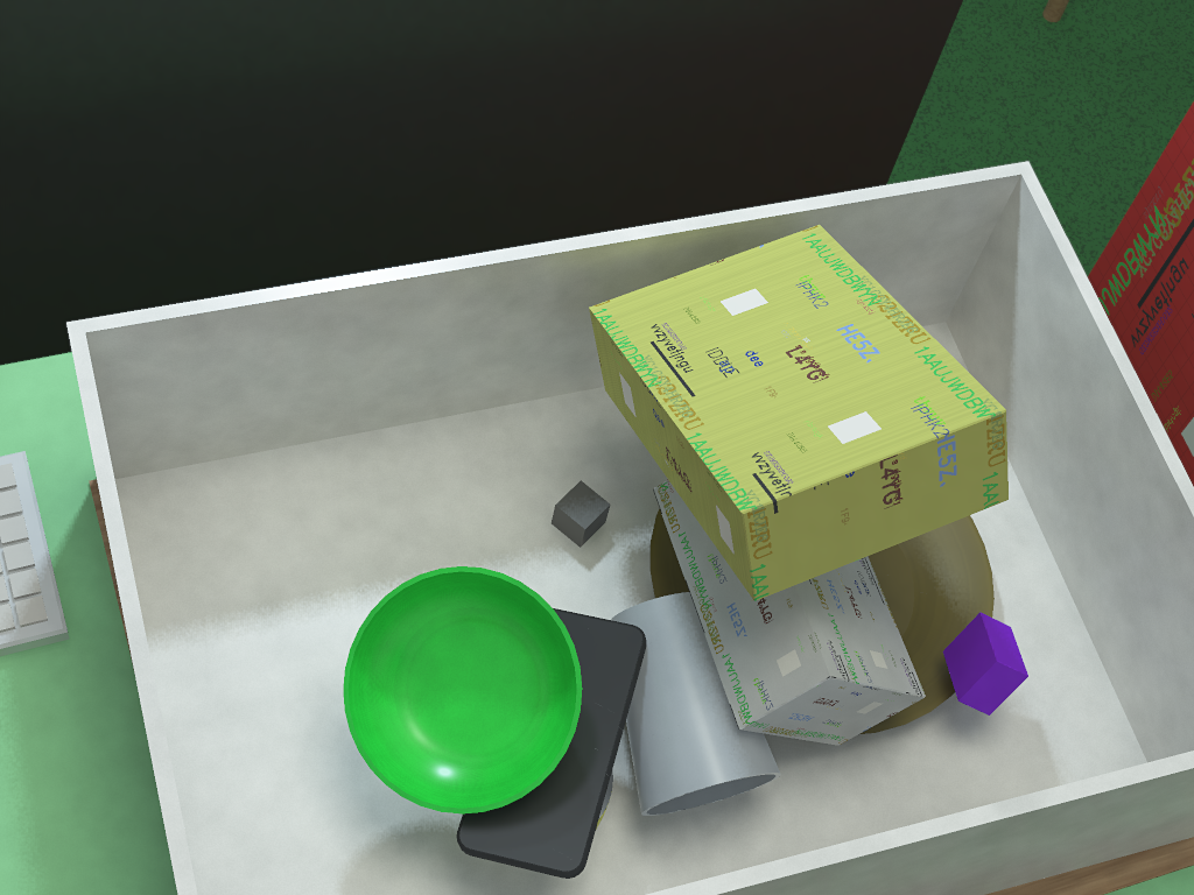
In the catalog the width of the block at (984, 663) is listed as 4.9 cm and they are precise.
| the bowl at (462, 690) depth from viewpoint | 106.1 cm |
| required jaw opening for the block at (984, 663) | 4.9 cm |
